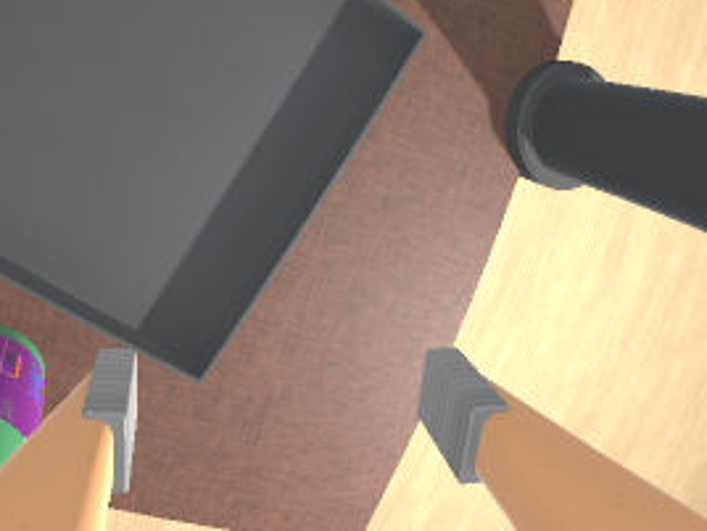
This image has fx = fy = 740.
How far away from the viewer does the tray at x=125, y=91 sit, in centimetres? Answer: 40.9
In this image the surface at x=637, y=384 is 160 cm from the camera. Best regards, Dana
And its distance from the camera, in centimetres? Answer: 160
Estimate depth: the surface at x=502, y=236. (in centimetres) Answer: 134.9
